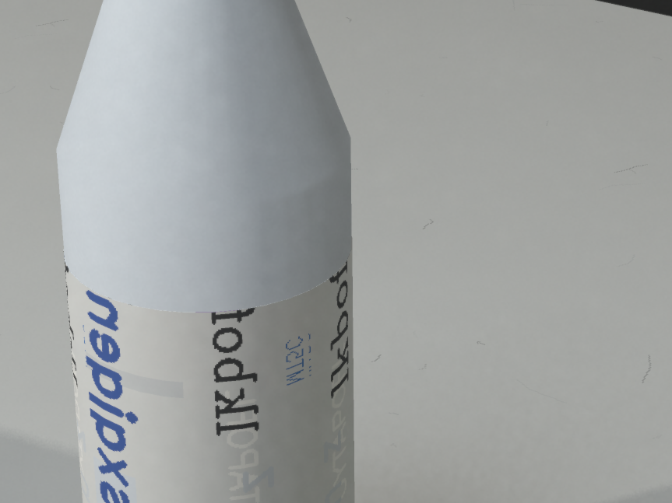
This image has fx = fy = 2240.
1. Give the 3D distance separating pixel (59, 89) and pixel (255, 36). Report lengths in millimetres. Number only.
417
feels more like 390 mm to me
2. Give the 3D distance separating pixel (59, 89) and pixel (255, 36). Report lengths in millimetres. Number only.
417
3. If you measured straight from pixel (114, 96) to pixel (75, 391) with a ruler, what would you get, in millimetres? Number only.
73
